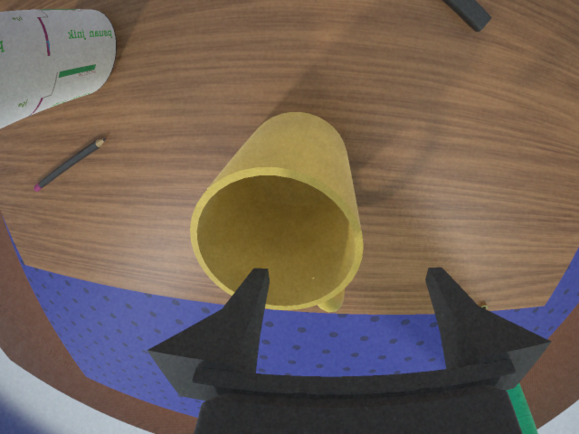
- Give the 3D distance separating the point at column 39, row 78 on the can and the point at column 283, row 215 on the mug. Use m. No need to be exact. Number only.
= 0.18
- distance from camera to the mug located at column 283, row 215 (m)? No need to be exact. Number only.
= 0.2
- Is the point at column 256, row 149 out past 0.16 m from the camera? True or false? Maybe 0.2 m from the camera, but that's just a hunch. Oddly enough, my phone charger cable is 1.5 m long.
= false
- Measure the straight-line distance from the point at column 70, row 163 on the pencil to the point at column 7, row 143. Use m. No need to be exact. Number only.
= 0.12
